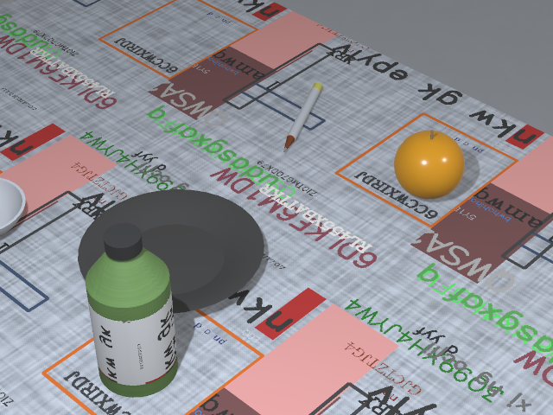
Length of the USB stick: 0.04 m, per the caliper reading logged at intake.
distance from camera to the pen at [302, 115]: 1.32 m
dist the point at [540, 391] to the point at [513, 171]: 0.3 m
